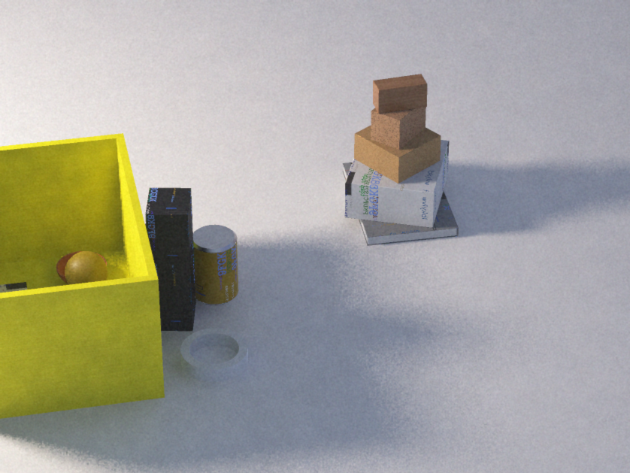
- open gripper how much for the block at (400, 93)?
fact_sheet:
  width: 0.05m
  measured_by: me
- 0.05m
